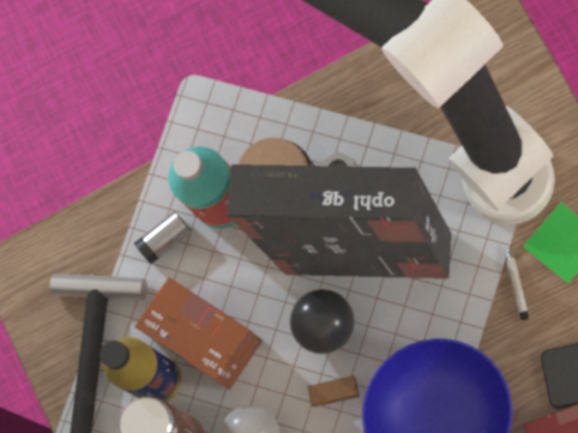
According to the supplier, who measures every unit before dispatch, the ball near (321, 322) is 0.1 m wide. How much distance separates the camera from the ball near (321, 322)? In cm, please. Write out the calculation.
Physical size ≈ 10.0 cm (your figure)
Opposite edges: (290, 321), (354, 321)
Size in the image = 354 − 290 = 64 px
Focal length ≈ 1960 px
Depth = focal length × physical size / size in the image = 1960 × 10.0 / 64 = 306.2 cm
